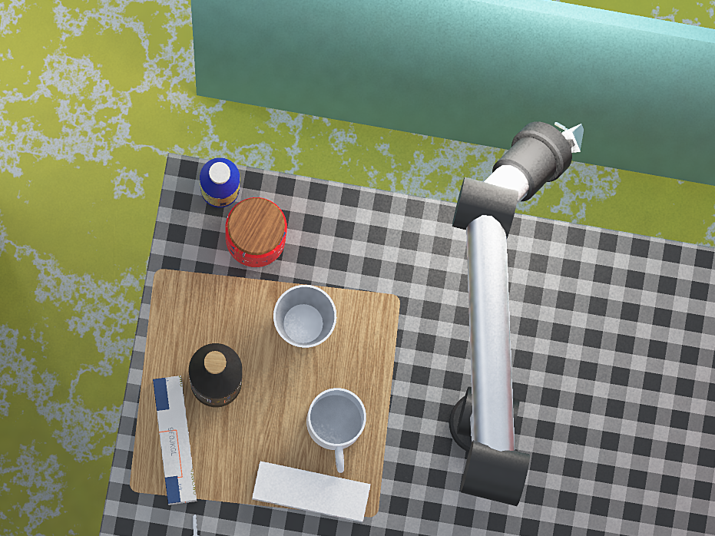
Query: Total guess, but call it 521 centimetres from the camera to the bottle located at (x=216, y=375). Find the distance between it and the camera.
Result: Around 385 centimetres.
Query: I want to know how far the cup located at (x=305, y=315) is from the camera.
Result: Around 413 centimetres.
